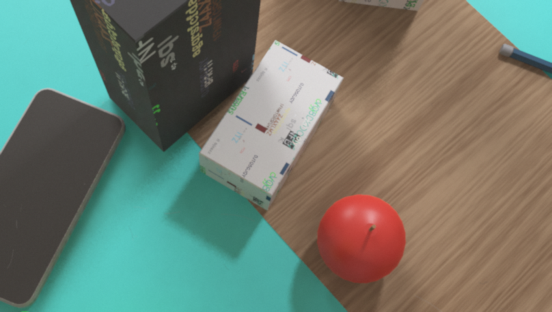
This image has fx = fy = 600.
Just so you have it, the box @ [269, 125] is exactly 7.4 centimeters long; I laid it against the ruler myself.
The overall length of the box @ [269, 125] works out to 7.4 centimeters.
